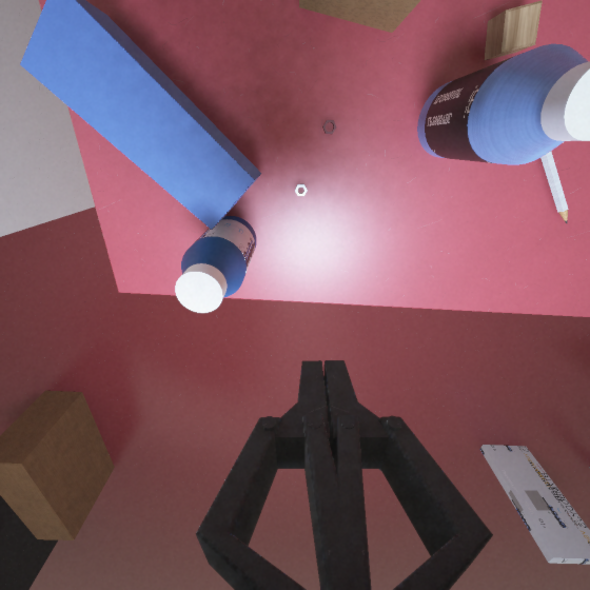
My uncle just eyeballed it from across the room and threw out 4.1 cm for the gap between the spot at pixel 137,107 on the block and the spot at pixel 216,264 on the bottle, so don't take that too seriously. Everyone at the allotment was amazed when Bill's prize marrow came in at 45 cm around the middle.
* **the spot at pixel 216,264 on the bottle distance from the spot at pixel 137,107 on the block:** 11.5 cm
